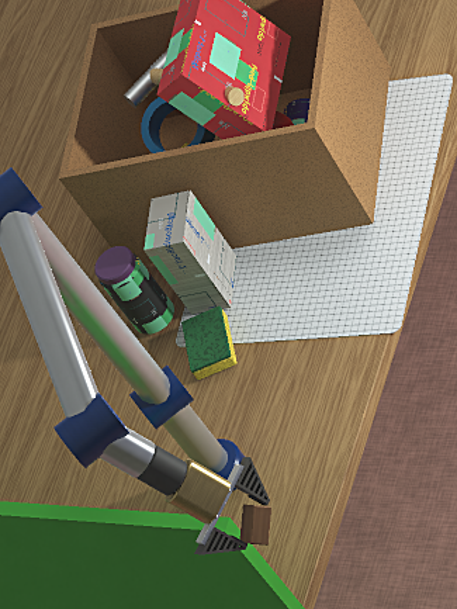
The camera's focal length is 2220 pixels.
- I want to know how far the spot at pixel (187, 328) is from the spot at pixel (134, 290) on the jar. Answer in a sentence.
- The segment joining the spot at pixel (134, 290) on the jar and the spot at pixel (187, 328) has a length of 9 centimeters.
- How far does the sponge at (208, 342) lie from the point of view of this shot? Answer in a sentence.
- The sponge at (208, 342) has a depth from the camera of 315 centimeters.
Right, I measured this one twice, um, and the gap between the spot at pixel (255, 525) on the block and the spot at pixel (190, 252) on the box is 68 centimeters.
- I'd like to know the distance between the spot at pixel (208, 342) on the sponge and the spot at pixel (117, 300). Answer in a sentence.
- The 3D distance between the spot at pixel (208, 342) on the sponge and the spot at pixel (117, 300) comes to 15 centimeters.
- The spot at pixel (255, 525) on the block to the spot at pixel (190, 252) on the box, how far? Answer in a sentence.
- Going straight from the spot at pixel (255, 525) on the block to the spot at pixel (190, 252) on the box covers 68 centimeters.
